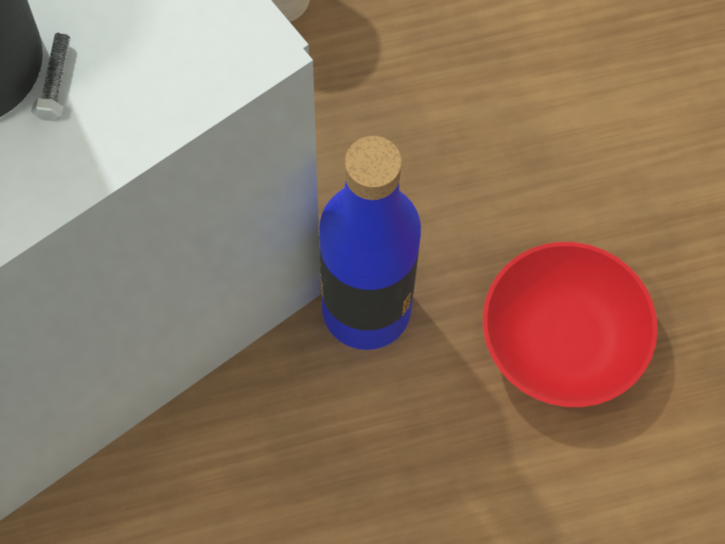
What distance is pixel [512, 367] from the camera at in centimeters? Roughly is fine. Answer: 101 cm
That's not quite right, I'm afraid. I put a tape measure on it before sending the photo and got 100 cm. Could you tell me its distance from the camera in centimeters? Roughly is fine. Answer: 100 cm
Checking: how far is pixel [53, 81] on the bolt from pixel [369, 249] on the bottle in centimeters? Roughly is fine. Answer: 23 cm
